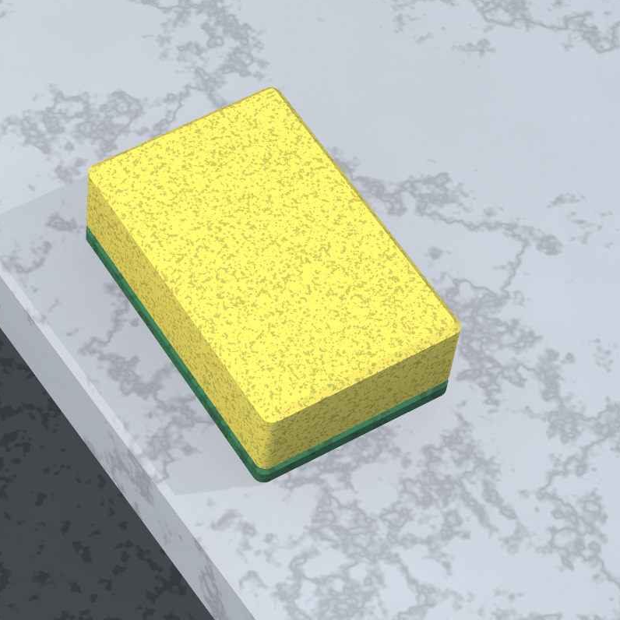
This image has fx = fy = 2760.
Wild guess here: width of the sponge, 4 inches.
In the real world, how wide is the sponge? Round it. ~3 inches
